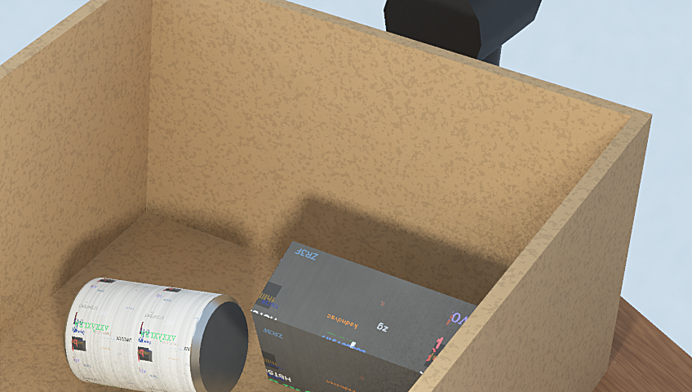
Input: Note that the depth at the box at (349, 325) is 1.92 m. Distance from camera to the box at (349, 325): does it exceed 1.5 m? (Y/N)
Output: Y
